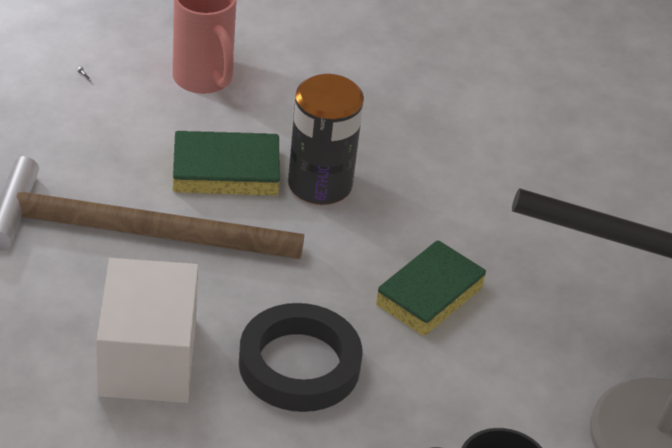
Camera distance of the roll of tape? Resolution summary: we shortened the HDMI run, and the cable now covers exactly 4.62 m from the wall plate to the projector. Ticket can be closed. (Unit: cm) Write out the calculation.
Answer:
Actual span ≈ 11.1 cm
Edge pixels: (239, 352), (361, 362)
Span in the image = √((361 − 239)² + (362 − 352)²) = 122 px
Focal length ≈ 1690 px
Distance = focal length × actual span ÷ span in the image = 1690 × 11.1 ÷ 122 = 153.8 cm
